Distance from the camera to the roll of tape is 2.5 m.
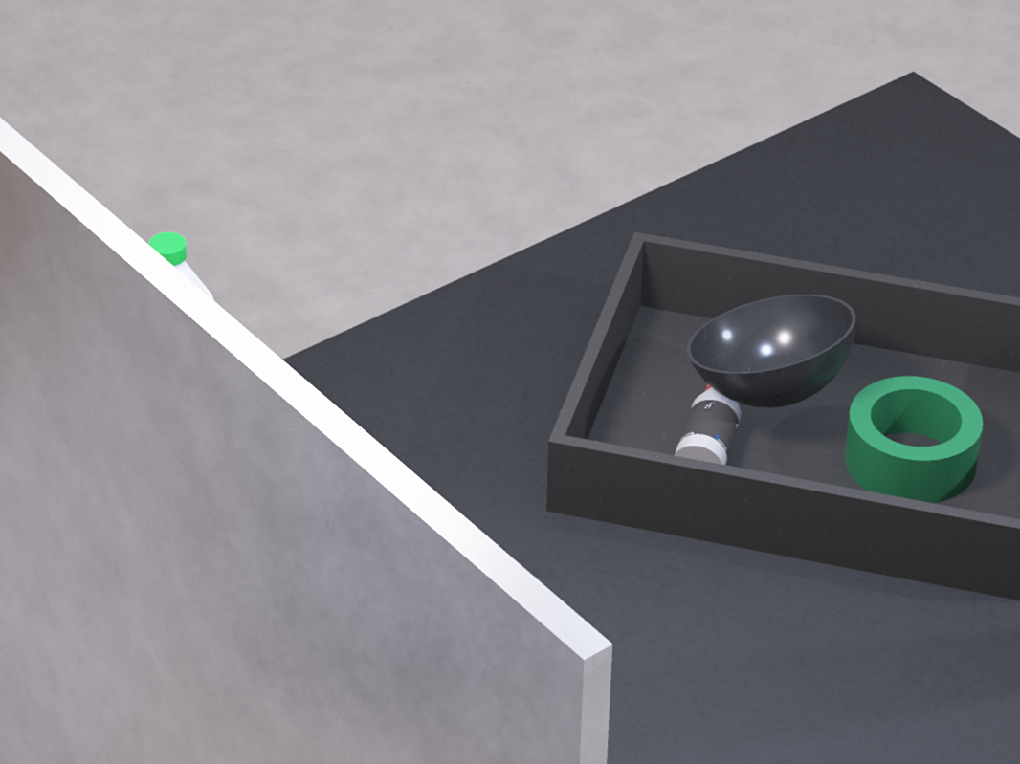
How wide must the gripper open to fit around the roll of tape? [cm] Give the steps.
Distance from the camera ~ 250.0 cm, as given
Edges: (848, 428), (979, 447)
Size in the image = sqrt((979 - 848)**2 + (447 - 428)**2) = 132 px
Focal length ~ 3090 px
Real size = distance from the camera * size in the image / focal length = 250.0 * 132 / 3090 = 10.7 cm
